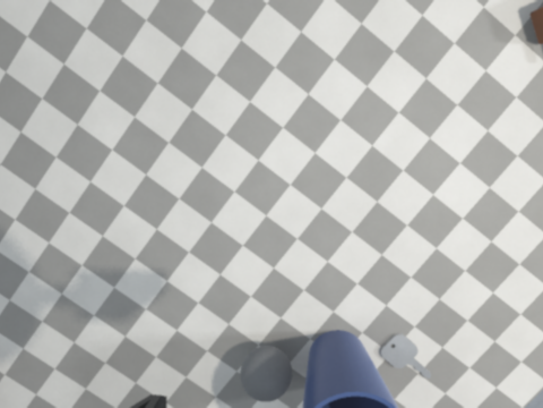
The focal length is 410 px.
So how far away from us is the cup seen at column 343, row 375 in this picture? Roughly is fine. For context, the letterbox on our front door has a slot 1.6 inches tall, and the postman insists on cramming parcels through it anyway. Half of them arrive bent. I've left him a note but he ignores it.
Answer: About 11 inches.
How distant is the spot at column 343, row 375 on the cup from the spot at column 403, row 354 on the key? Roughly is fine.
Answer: About 4 inches.
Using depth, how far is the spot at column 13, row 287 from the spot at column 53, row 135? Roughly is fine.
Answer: About 5 inches.
